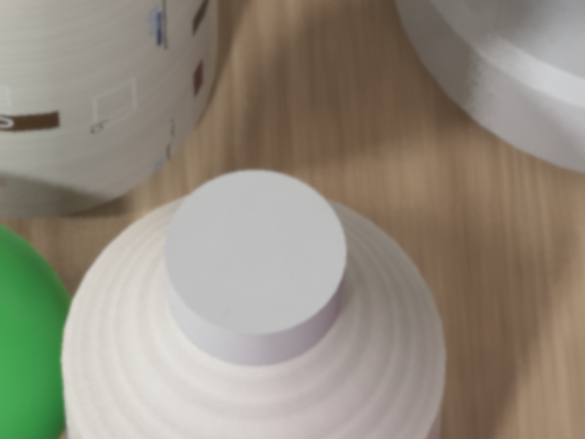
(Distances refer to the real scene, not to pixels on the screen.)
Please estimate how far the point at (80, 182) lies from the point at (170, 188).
About 2.6 centimeters.
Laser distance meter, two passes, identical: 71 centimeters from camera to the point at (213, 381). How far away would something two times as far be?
142 centimeters.
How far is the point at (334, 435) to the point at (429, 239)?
About 14.1 centimeters.
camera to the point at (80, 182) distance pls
About 83.7 centimeters.
